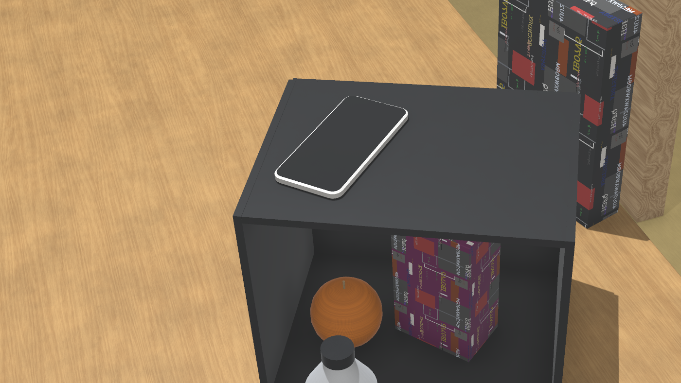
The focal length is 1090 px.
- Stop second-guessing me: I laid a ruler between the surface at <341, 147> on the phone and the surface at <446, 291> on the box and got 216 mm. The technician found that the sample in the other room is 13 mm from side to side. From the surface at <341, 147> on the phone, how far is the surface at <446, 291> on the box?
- 216 mm.
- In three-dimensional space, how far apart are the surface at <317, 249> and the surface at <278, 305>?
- 189 mm.
